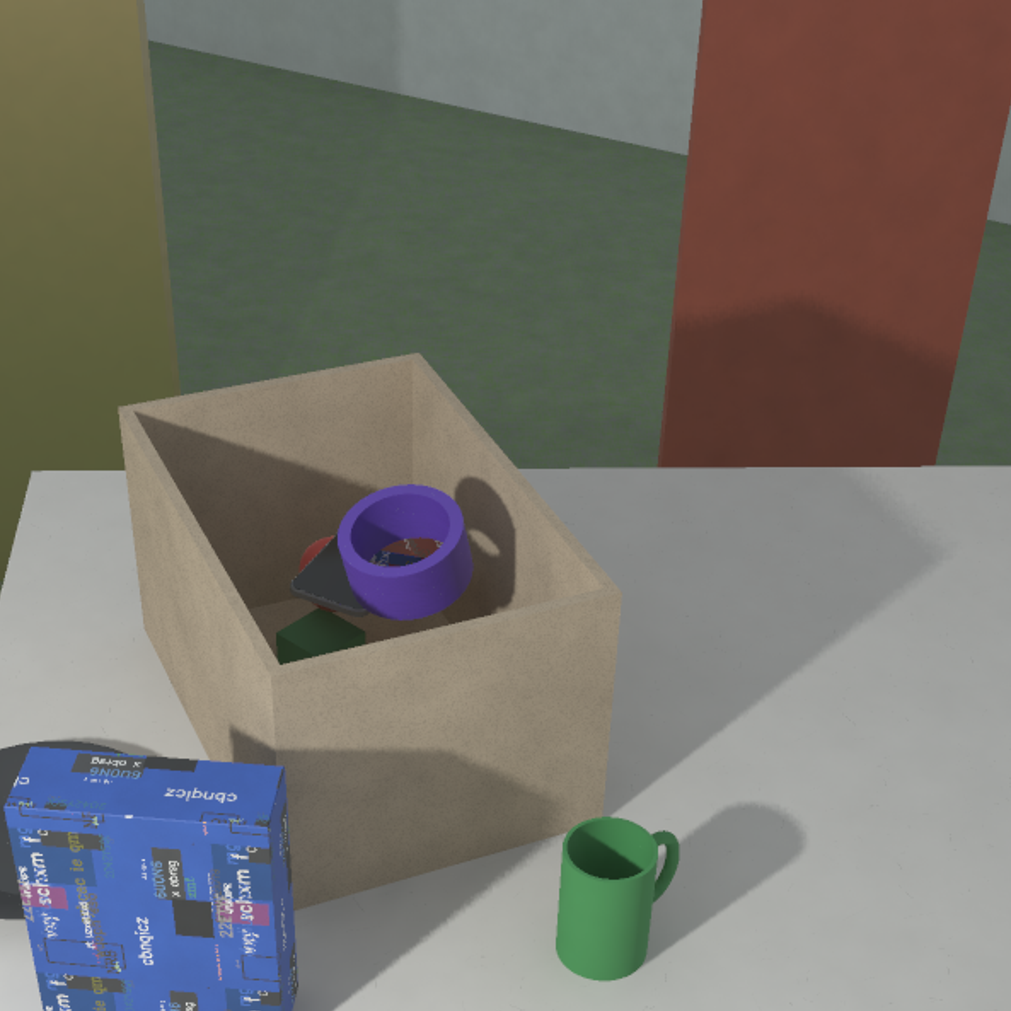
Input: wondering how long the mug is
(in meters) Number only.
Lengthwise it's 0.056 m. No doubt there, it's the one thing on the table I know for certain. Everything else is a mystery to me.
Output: 0.056
